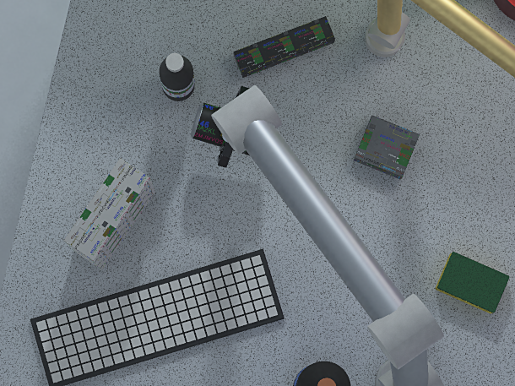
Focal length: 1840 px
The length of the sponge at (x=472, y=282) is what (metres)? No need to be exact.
0.1 metres
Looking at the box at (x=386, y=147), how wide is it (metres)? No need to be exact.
0.1 metres
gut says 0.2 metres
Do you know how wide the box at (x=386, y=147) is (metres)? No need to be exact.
0.1 metres
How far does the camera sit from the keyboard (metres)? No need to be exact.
3.3 metres
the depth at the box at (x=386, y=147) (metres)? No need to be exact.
3.3 metres
